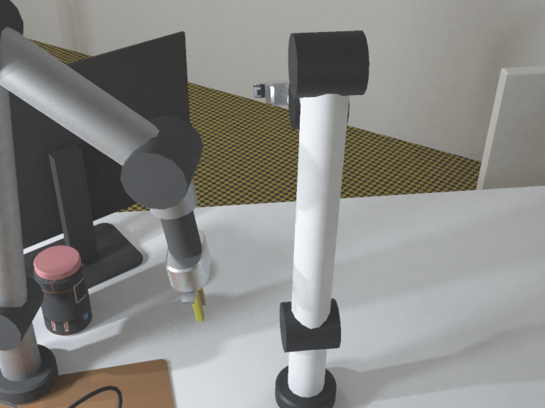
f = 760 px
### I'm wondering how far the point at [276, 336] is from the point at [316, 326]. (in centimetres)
About 26.7 cm.

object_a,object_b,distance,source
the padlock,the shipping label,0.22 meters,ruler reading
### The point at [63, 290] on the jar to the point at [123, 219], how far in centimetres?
About 38 cm.

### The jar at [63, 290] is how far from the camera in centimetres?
About 133.6 cm.

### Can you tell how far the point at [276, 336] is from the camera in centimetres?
About 141.3 cm.

